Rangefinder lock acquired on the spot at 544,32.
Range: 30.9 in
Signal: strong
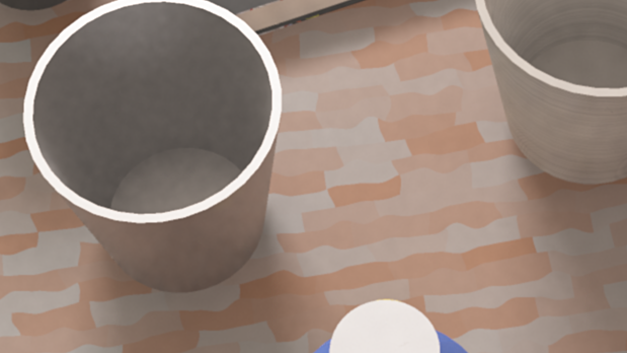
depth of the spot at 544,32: 30.9 in.
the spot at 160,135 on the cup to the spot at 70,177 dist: 2.3 in.
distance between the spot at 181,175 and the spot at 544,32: 5.9 in.
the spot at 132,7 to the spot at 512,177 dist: 6.5 in.
